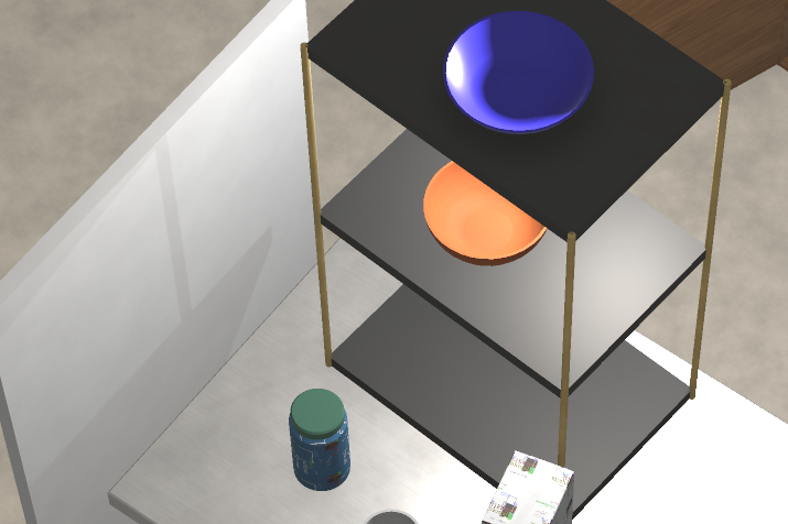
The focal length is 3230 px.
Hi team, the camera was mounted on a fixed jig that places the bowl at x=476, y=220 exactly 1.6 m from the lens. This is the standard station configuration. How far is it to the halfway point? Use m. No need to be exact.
0.8 m.
